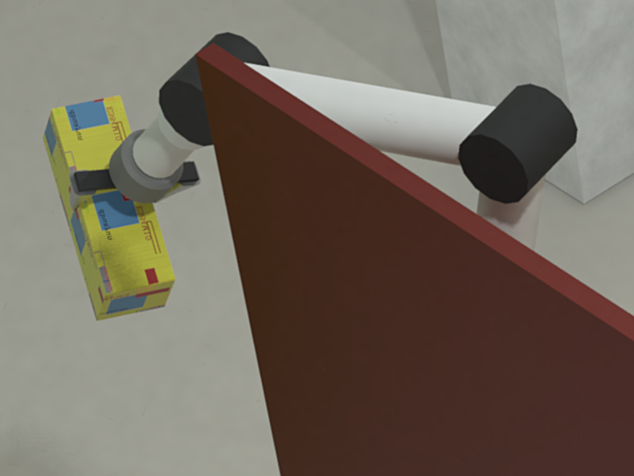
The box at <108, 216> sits 4.65 m from the camera.
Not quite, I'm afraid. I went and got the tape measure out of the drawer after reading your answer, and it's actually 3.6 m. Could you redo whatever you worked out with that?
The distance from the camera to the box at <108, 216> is 3.6 m.
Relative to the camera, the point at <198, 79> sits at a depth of 3.44 m.
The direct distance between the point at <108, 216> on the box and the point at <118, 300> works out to 0.06 m.
